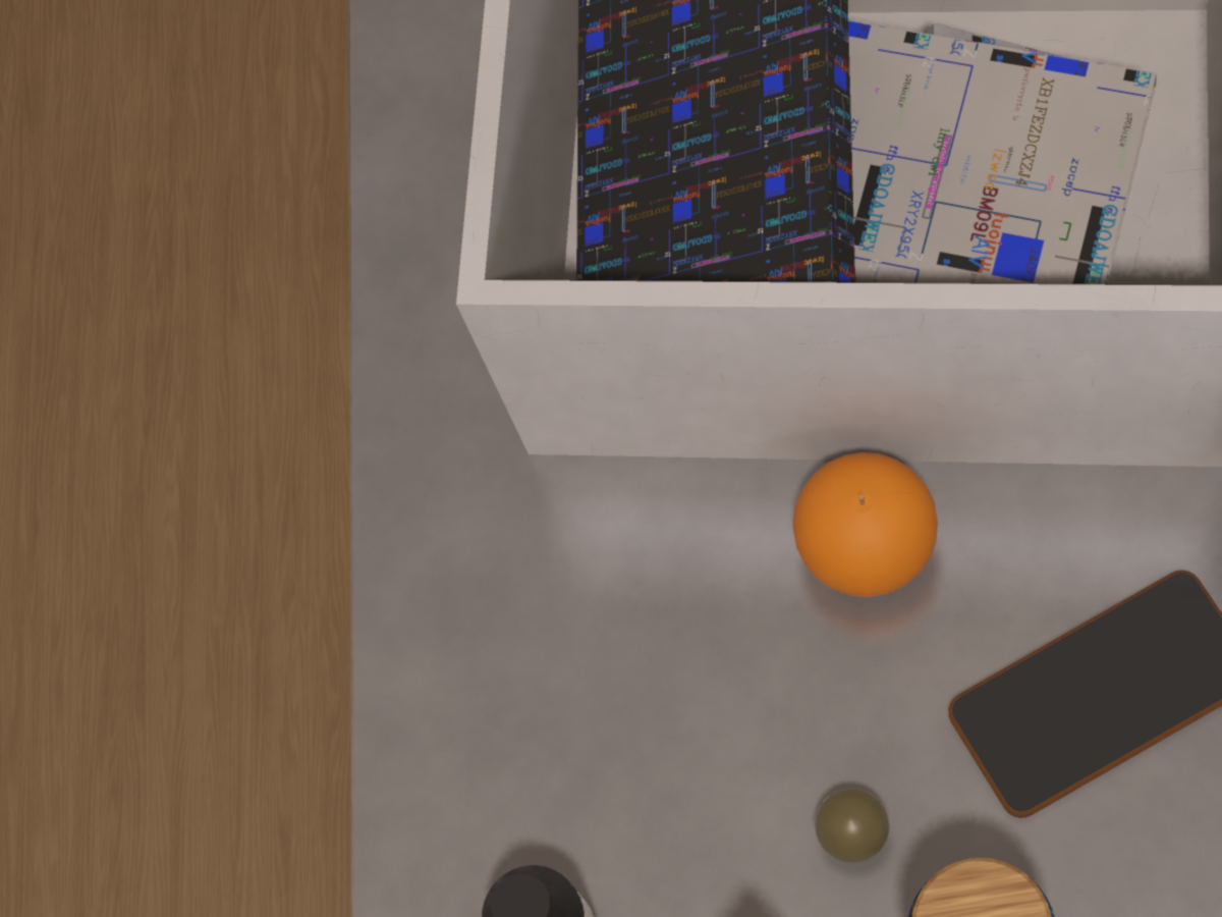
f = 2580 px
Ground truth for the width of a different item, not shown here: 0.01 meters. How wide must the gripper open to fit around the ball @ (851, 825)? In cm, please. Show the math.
Depth ≈ 136.3 cm
Edge pixels: (815, 825), (889, 825)
Size in pixels = 889 − 815 = 74 px
Actual size = depth × size in pixels ÷ focal length = 136.3 × 74 ÷ 2580 = 3.9 cm
